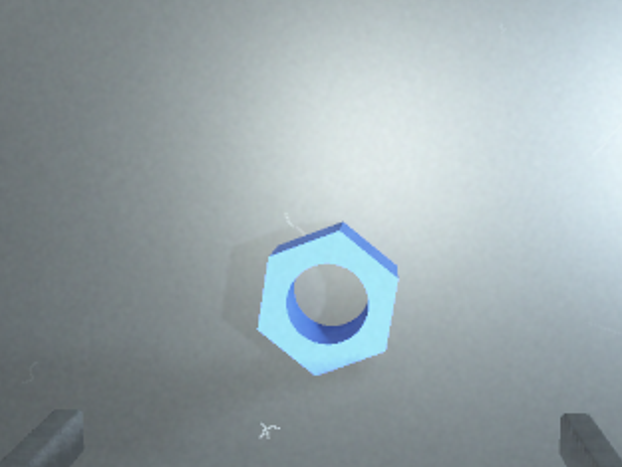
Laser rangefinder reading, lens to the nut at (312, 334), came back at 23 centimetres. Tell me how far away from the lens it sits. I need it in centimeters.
23

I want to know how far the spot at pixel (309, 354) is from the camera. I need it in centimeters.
22.5

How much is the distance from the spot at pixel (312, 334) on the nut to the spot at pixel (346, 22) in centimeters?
9.5

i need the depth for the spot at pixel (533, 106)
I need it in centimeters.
22.7

